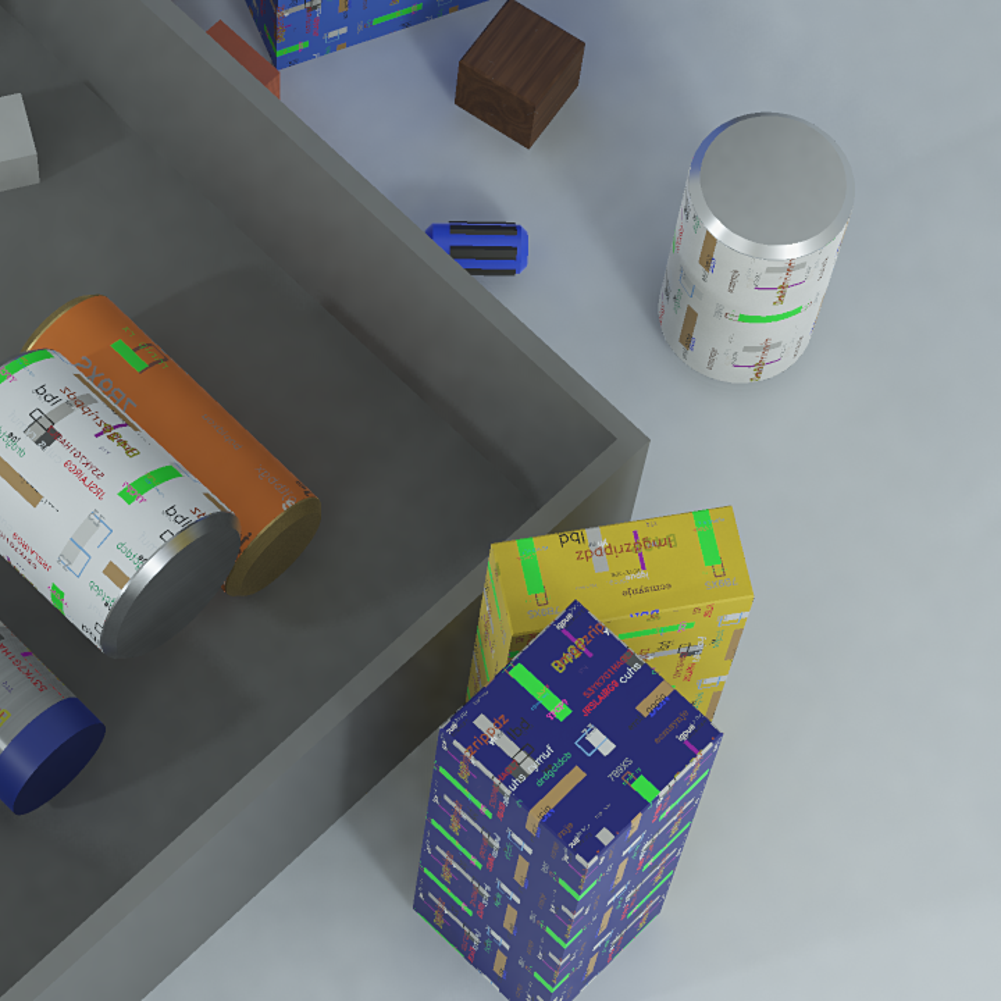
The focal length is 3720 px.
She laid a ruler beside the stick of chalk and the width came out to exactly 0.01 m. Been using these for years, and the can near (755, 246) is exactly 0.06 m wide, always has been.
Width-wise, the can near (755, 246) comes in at 0.06 m.
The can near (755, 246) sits 1.35 m from the camera.
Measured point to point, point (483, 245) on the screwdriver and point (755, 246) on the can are 0.14 m apart.
